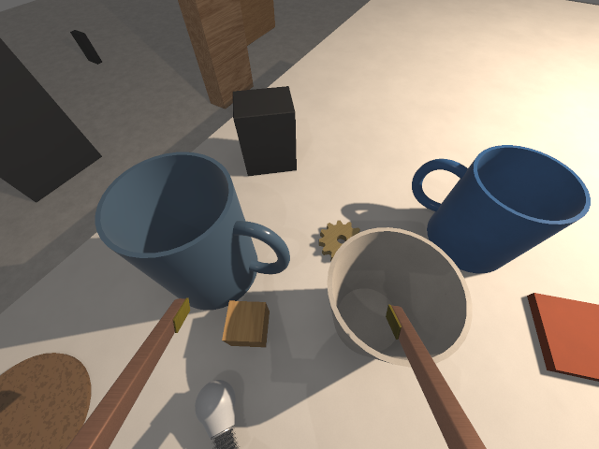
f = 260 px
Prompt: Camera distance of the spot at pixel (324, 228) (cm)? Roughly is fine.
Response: 28cm from the camera.

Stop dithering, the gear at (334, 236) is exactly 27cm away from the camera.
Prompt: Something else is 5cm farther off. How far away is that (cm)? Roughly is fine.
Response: Going by the figure you gave, it's 32cm.

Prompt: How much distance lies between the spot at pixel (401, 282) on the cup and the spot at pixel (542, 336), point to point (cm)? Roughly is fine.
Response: Straight line: 13cm.

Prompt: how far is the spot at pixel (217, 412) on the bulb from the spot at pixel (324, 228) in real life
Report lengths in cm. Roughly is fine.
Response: Straight line: 19cm.

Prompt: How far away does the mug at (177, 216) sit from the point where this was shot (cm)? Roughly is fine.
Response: Depth: 24cm.

